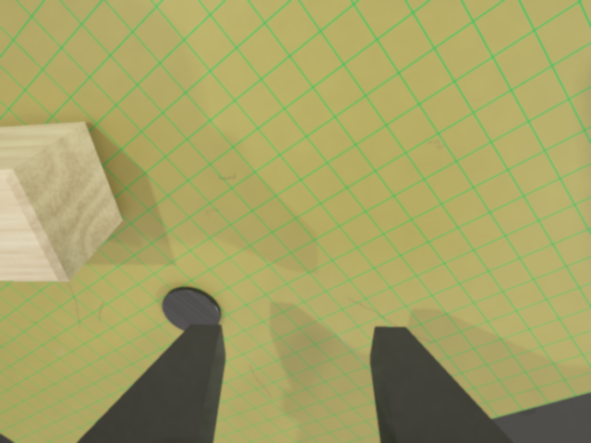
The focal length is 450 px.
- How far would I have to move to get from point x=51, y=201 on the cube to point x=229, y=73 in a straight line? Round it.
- roughly 5 cm
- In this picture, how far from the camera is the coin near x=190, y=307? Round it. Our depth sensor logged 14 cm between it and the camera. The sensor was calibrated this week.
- 14 cm
